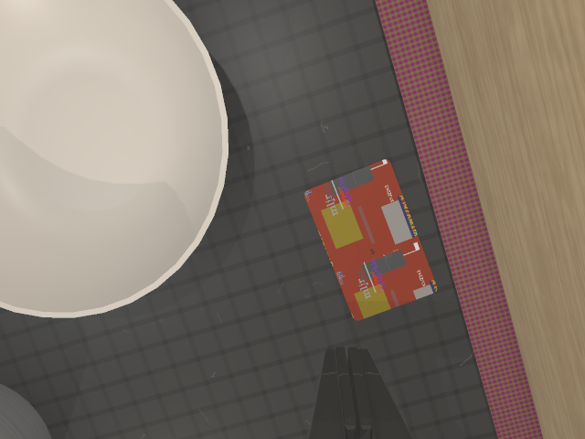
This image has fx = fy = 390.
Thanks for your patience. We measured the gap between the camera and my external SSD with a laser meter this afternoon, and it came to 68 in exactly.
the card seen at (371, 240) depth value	9 in
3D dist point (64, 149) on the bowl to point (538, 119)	28 in
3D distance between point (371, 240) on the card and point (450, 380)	4 in
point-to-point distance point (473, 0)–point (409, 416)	31.6 in
